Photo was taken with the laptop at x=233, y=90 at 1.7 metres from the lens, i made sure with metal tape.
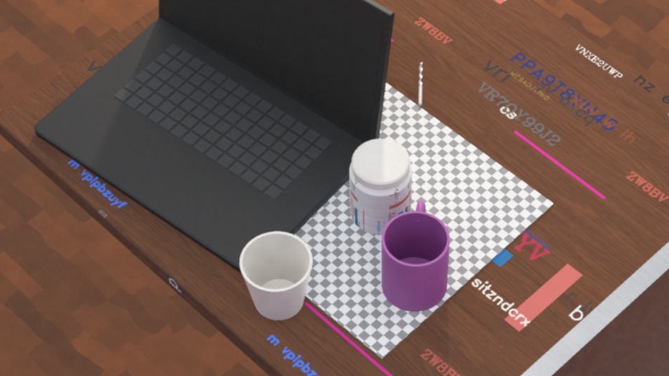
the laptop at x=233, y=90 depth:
1.7 metres
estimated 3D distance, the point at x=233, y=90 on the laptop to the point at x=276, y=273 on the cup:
0.22 metres
